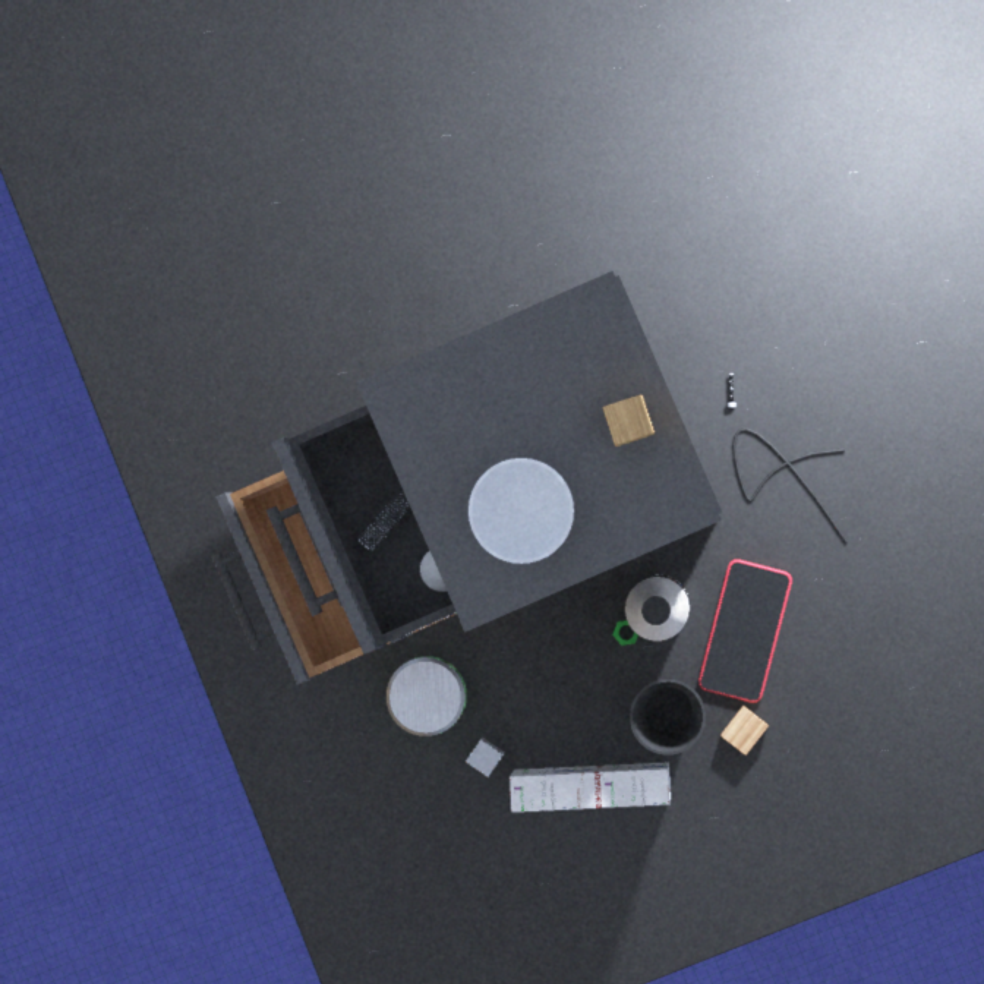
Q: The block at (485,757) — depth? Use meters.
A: 3.27m.
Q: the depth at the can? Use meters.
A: 3.26m.
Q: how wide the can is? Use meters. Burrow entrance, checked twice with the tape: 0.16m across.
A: 0.09m.
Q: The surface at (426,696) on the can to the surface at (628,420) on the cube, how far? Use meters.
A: 0.7m.
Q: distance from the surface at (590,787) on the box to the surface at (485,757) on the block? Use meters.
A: 0.13m.
